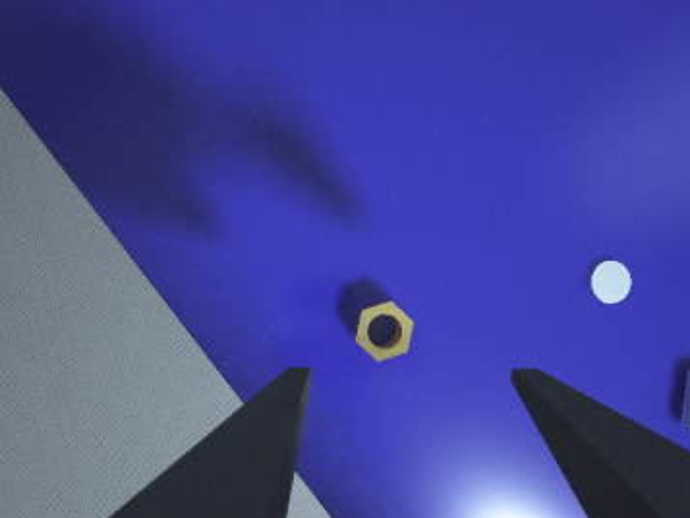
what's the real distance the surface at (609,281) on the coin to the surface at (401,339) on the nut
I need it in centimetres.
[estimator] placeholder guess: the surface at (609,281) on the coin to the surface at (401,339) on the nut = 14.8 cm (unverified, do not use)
12.2 cm.
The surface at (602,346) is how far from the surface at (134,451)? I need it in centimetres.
109.4 cm.
